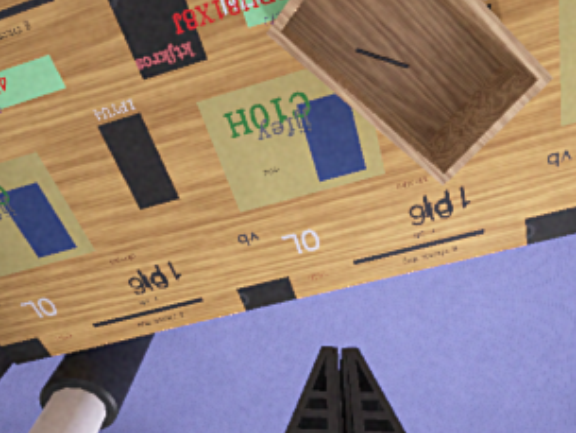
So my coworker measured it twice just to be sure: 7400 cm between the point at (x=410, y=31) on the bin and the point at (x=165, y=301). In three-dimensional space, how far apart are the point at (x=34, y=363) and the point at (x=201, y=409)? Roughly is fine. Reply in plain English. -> About 63 cm apart.
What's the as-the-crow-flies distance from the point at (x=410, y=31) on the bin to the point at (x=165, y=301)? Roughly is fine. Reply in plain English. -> I think there's been a mix-up: it looks like 35 cm, not 7400 cm.
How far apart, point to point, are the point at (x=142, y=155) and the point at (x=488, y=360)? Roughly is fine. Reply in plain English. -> Roughly 156 cm.
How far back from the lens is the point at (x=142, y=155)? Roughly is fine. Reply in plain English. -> Depth: 41 cm.
